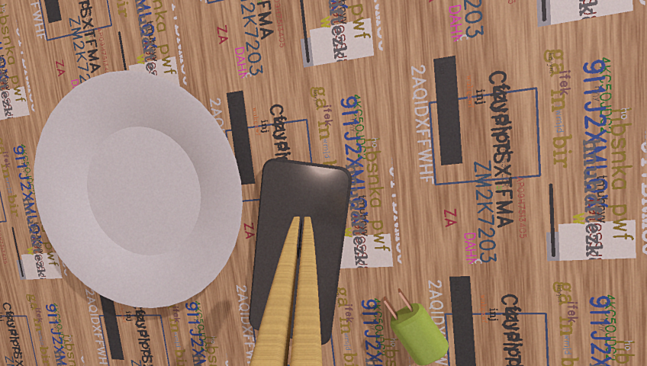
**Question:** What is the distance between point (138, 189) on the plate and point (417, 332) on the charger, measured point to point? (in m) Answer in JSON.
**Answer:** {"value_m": 0.25}

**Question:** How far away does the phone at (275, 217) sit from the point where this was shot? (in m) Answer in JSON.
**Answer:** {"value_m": 0.223}

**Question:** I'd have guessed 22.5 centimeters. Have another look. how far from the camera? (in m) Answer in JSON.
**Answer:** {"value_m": 0.223}

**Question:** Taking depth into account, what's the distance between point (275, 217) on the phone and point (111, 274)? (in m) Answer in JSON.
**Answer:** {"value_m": 0.161}

